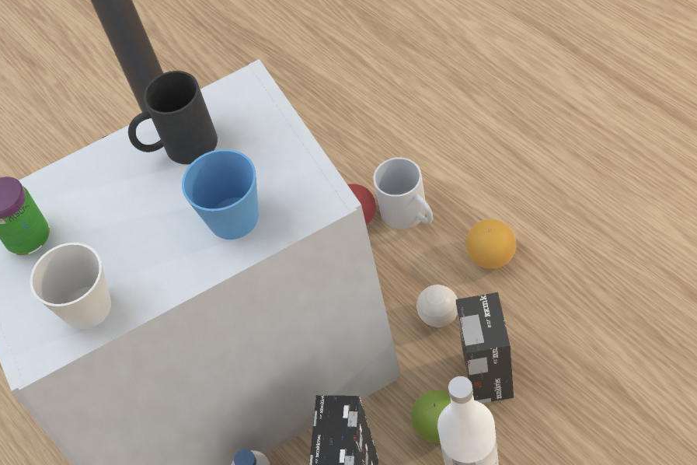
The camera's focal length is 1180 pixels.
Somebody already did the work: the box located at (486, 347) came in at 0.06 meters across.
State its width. 0.06 meters wide.
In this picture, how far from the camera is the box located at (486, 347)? The camera is 1.5 meters from the box located at (486, 347).
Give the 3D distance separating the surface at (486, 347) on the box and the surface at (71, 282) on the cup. I get 0.53 meters.
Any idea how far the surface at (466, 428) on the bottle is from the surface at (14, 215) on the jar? 0.58 meters
